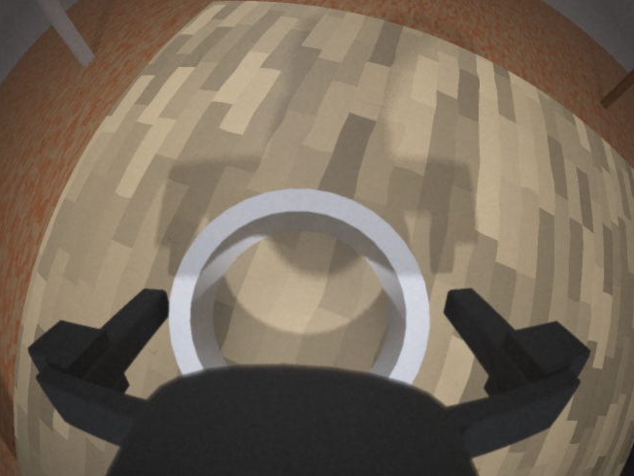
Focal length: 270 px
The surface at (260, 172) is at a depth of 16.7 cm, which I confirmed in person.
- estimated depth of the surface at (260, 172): 16.7 cm.
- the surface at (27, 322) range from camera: 13.2 cm.
